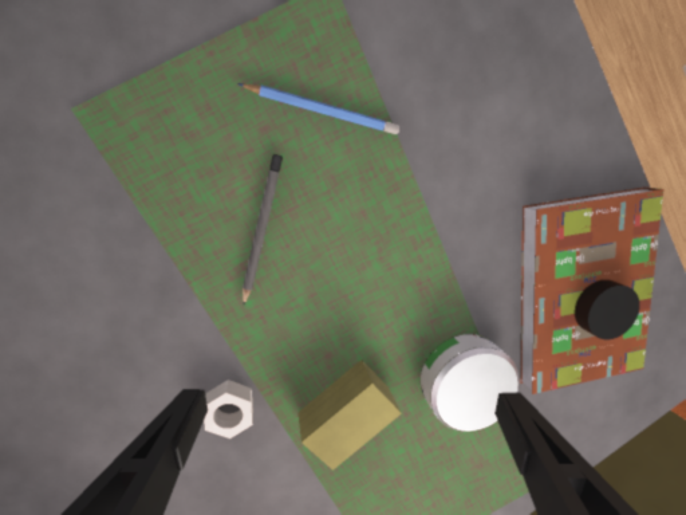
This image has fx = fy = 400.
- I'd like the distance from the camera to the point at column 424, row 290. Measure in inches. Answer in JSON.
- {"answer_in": 14.2}
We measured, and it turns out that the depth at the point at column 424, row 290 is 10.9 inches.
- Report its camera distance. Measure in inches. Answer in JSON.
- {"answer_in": 10.9}
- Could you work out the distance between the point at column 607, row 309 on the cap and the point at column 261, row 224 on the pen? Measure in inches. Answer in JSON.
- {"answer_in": 9.4}
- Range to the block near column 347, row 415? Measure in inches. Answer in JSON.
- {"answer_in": 10.1}
